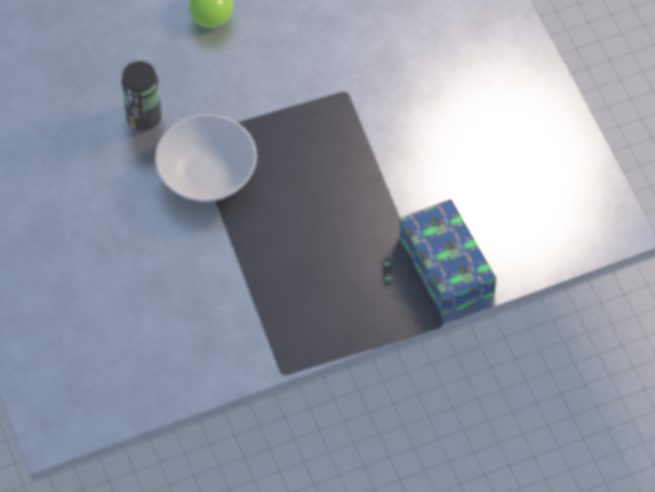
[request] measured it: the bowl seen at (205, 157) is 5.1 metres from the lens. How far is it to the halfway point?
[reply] 2.55 metres
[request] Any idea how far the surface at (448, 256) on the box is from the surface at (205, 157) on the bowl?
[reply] 0.51 metres
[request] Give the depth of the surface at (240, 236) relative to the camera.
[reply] 5.02 metres
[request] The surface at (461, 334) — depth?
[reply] 5.68 metres
